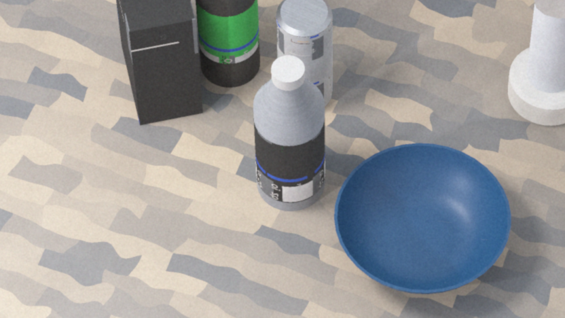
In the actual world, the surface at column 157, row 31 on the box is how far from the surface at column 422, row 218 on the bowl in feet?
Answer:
1 foot.
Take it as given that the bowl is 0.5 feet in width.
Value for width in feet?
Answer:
0.5 feet.
